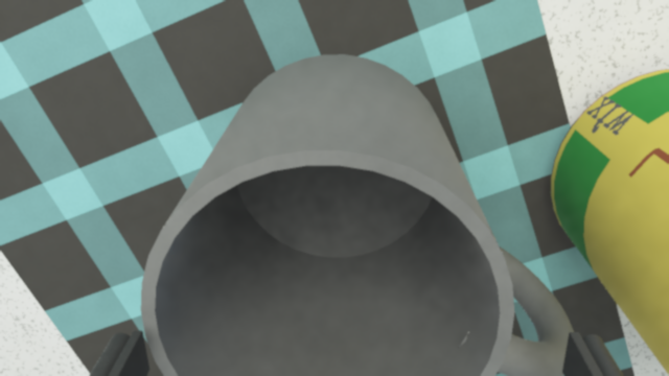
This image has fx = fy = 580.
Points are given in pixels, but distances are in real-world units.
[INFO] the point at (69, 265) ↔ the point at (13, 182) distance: 3.9 cm
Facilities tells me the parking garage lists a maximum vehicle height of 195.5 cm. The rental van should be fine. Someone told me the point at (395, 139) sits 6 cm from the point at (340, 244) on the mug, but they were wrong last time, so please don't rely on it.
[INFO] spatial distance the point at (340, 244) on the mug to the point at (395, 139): 10.1 cm
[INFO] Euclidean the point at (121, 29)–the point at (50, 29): 2.4 cm
